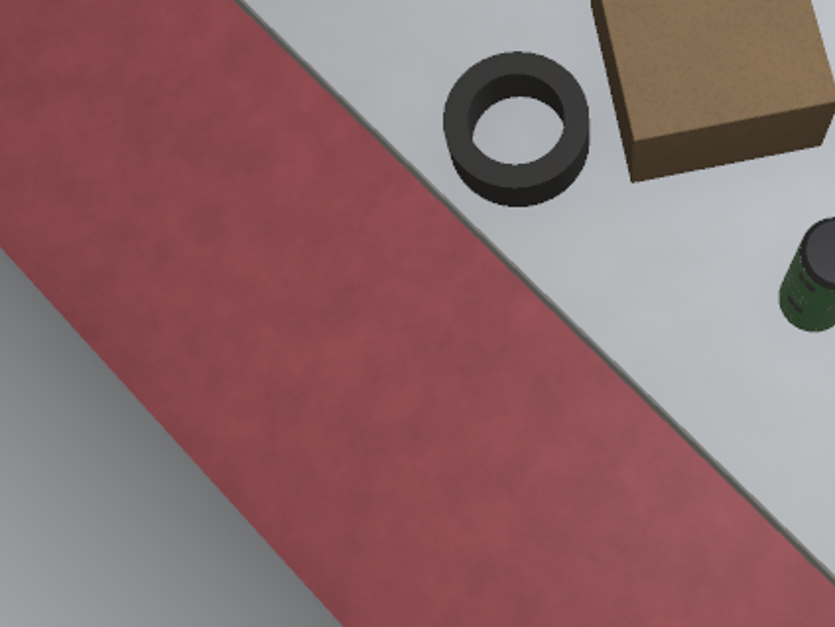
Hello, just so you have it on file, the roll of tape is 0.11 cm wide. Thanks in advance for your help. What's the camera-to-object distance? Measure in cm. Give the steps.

0.11 cm can't be right, so I'll go by the picture.
Actual size: about 11.2 cm
Edge pixels: (444, 129), (587, 129)
Size in the image = 587 - 444 = 143 px
Focal length: about 1410 px
Distance = focal length * actual size / size in the image = 1410 * 11.2 / 143 = 110.4 cm
